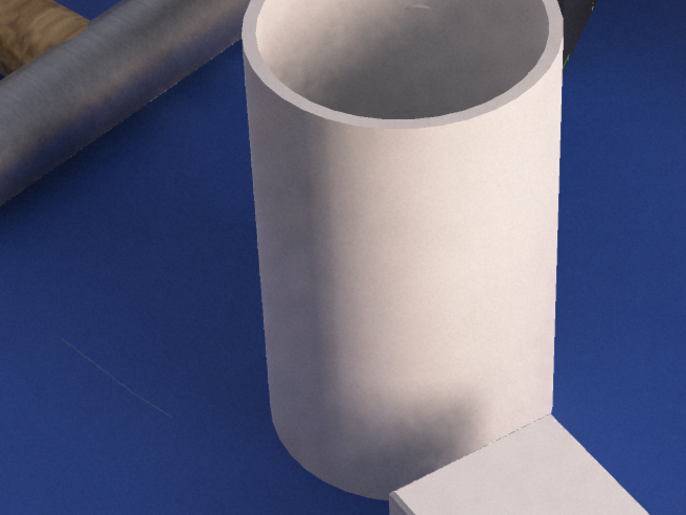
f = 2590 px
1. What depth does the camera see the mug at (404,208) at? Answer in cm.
53.5 cm
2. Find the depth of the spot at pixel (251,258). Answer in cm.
65.9 cm
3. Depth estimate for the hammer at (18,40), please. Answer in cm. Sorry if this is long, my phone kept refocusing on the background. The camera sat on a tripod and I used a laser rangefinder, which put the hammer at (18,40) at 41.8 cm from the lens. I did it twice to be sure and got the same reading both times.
41.8 cm
